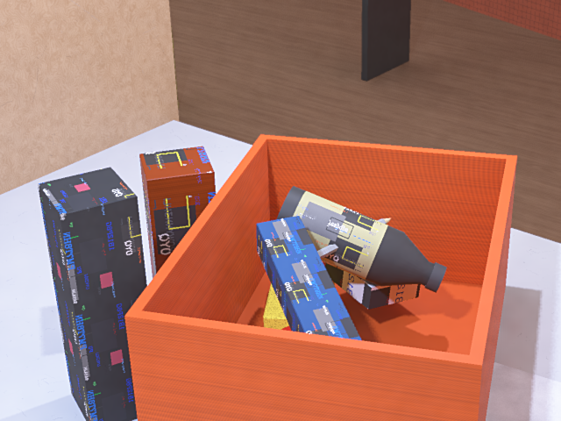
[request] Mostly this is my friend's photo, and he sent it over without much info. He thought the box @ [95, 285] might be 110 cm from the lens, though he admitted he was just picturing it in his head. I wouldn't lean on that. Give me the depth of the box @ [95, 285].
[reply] 89.5 cm.
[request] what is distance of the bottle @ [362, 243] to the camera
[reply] 103.1 cm.
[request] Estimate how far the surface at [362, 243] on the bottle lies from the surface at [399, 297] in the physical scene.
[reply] 9.9 cm.
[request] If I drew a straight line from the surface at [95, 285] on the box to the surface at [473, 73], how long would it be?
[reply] 353.6 cm.
